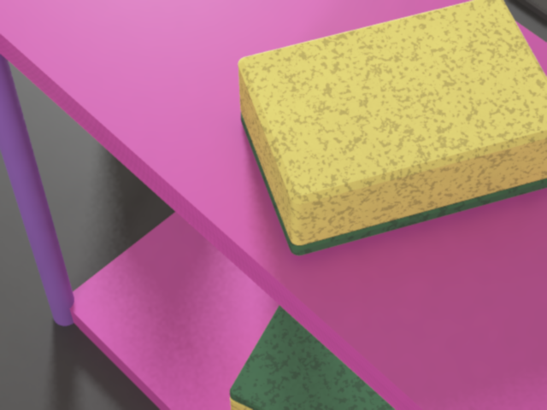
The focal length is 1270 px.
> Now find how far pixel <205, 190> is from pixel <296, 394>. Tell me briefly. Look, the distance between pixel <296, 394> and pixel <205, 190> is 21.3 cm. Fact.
It's 21.3 cm, as stated.
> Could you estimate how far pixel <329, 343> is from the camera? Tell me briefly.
The camera is 44.3 cm from pixel <329, 343>.
